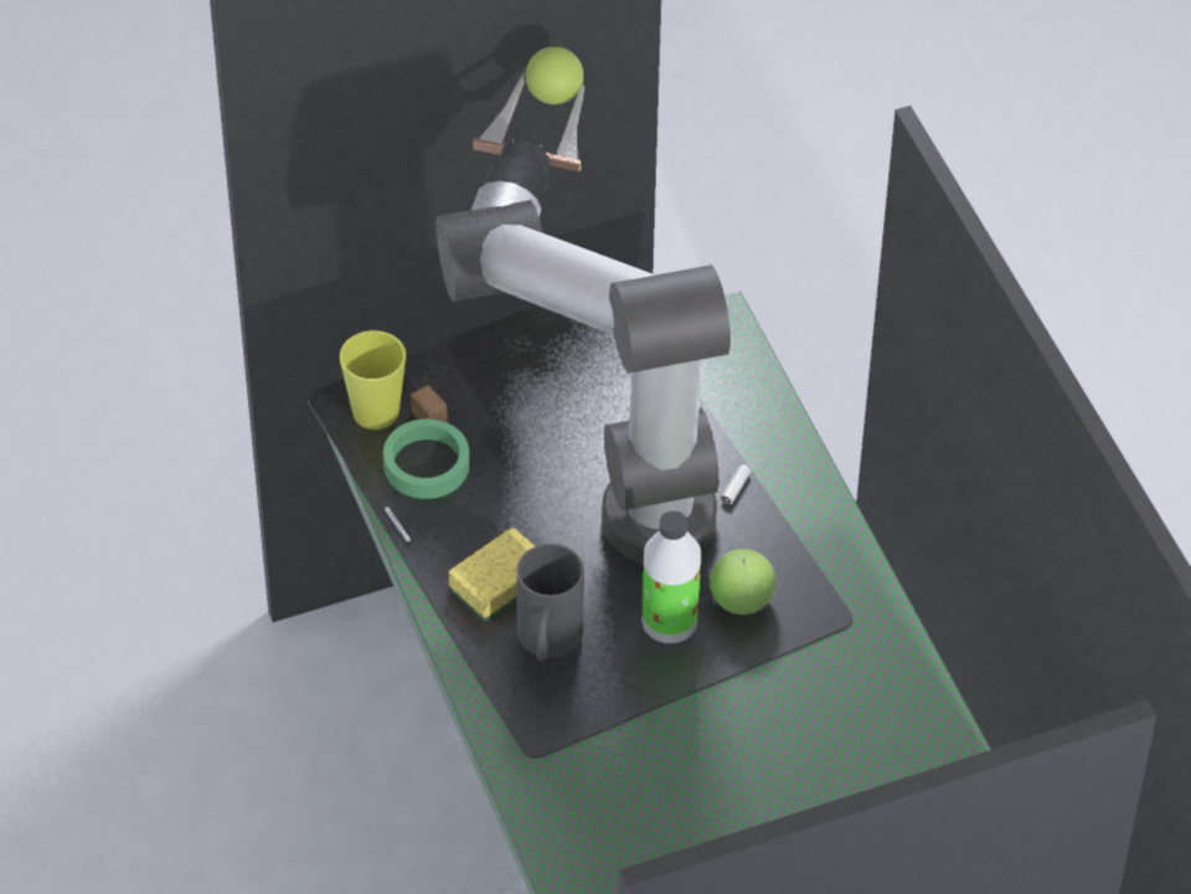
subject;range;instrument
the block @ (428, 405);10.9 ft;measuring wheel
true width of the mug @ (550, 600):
0.2 ft.
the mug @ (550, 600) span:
0.3 ft.
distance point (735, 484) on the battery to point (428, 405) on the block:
0.9 ft.
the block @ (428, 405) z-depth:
10.9 ft.
